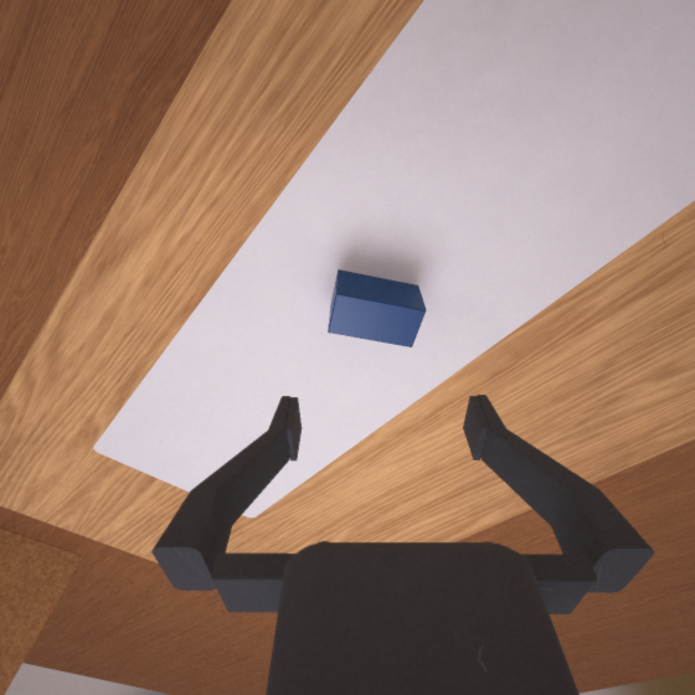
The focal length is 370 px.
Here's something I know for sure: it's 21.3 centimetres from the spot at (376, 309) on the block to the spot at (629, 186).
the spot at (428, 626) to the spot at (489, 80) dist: 29.9 centimetres.
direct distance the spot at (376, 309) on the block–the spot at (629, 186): 21.3 centimetres.
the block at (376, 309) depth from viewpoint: 29.5 centimetres.
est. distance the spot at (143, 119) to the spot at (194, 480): 84.9 centimetres.
